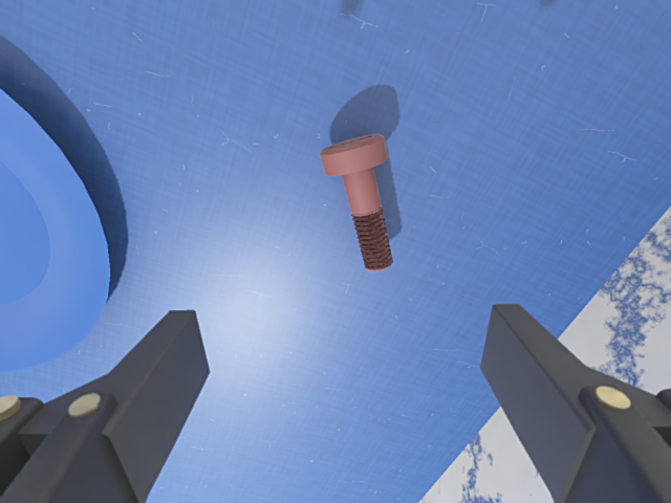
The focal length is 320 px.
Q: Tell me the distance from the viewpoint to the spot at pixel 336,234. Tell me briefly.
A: Along the camera's viewing axis, the spot at pixel 336,234 is 228 mm out.
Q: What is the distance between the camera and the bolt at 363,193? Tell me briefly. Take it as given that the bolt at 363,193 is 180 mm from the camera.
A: The bolt at 363,193 is at a depth of 180 mm.
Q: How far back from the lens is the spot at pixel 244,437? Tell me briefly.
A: The range from the camera to the spot at pixel 244,437 is 297 mm.
